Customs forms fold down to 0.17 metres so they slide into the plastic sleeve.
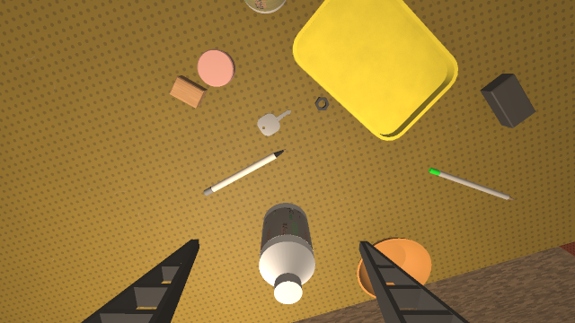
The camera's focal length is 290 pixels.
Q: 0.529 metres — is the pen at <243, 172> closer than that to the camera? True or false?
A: True.
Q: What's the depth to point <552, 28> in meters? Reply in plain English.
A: I'd say 0.365 metres.
